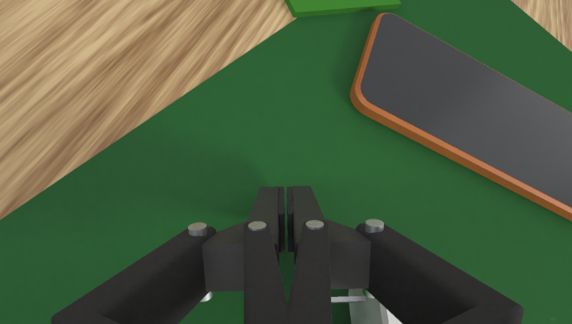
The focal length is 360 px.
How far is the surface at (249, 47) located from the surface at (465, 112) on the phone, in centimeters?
Around 11.3 centimetres.
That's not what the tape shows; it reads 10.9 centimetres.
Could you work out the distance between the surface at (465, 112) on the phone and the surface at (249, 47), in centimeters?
10.9 centimetres
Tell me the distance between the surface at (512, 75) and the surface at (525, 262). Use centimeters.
I get 11.7 centimetres.
